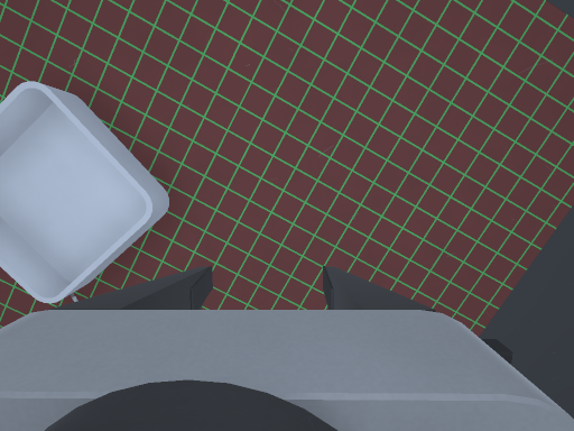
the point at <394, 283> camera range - 35.9 cm
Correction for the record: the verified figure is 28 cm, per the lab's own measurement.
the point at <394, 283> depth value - 28 cm
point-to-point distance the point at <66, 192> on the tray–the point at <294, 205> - 20.3 cm
